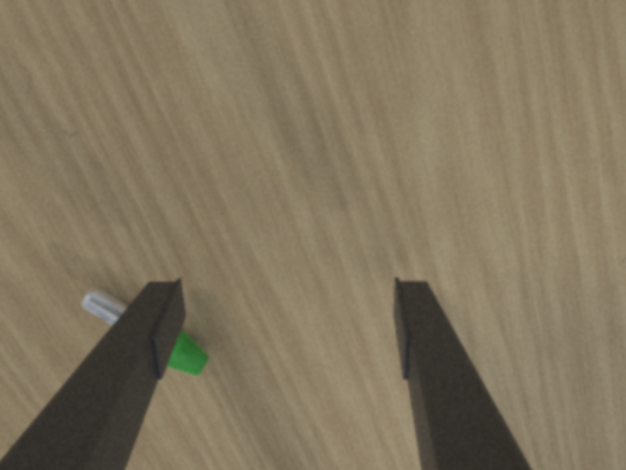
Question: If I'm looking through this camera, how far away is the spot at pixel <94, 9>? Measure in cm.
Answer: Looks like 11.3 cm.

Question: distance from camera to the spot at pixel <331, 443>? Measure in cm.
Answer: Looks like 16.4 cm.

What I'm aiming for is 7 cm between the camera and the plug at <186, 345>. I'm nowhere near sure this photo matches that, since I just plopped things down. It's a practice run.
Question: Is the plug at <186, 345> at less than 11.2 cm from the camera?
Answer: nope

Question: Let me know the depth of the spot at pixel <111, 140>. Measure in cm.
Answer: About 12.4 cm.

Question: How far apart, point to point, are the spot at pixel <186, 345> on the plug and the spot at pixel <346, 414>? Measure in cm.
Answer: approx 4.7 cm

